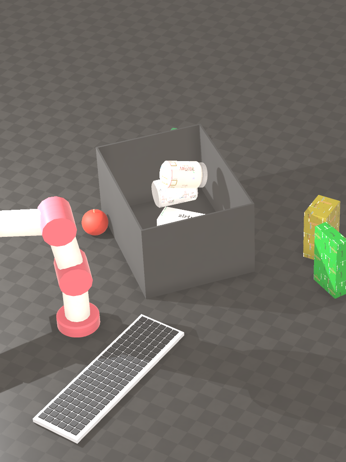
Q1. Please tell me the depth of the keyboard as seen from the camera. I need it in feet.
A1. 10.8

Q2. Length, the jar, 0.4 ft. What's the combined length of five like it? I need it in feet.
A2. 2

